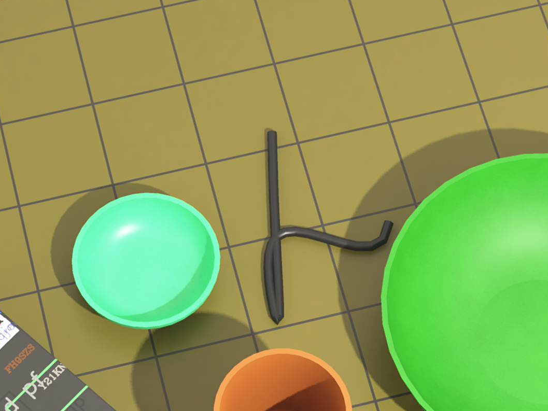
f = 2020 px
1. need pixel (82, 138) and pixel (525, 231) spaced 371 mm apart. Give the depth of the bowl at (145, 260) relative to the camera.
1196 mm.
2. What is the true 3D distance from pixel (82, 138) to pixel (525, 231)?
276 mm.
